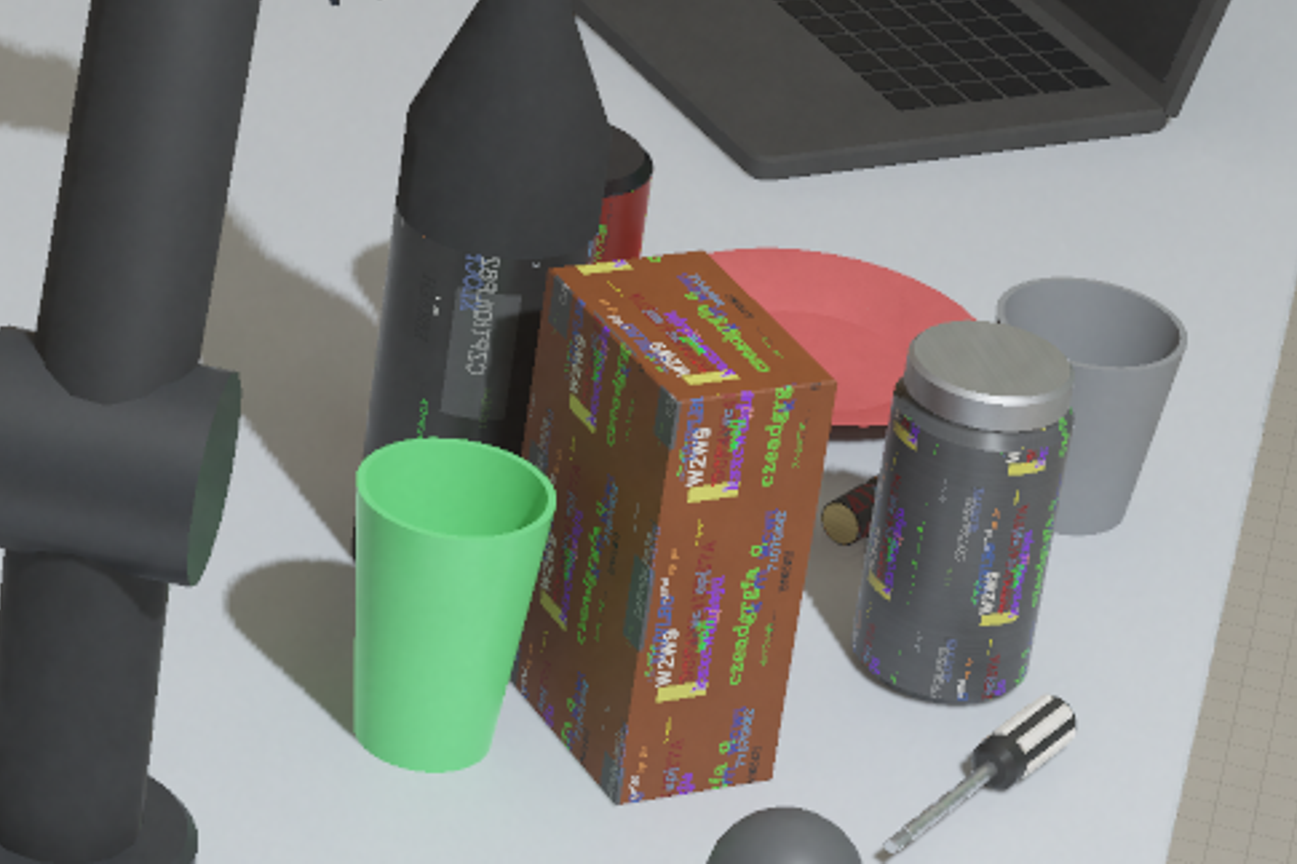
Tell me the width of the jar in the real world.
7 cm.

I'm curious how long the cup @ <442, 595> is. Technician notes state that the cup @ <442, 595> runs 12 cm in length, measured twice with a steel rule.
12 cm.

